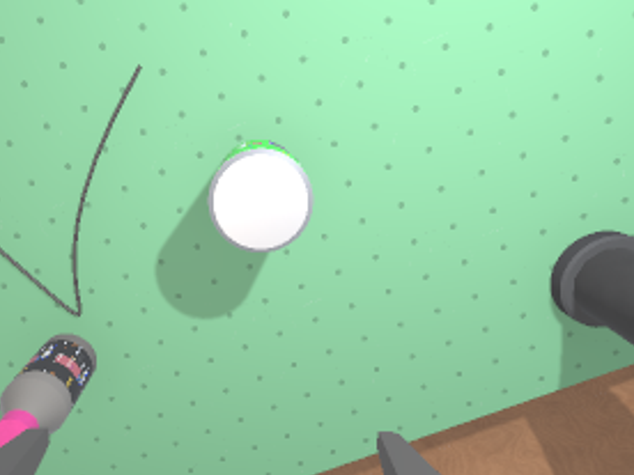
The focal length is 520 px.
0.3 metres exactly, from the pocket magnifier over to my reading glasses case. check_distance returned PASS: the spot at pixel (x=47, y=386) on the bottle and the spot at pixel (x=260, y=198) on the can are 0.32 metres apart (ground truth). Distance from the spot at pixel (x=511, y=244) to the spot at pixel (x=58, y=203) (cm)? 56.6 cm
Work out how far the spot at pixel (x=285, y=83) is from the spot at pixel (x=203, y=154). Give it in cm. I get 12.6 cm.
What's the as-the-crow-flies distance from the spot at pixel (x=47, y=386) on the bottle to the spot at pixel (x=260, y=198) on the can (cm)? 32 cm
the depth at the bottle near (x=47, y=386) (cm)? 52.8 cm.
